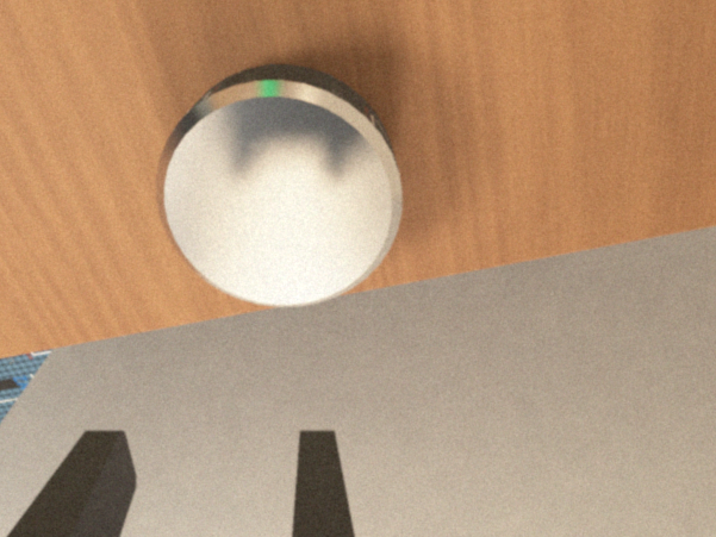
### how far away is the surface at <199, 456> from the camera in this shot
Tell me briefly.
Close to 525 millimeters.

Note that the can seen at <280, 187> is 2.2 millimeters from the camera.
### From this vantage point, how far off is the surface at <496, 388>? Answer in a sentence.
That's 525 millimeters.

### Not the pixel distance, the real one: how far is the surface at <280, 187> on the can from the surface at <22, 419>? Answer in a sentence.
My estimate is 606 millimeters.

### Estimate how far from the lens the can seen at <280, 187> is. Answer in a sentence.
2.2 millimeters can't be right. It looks like about 182 millimeters.

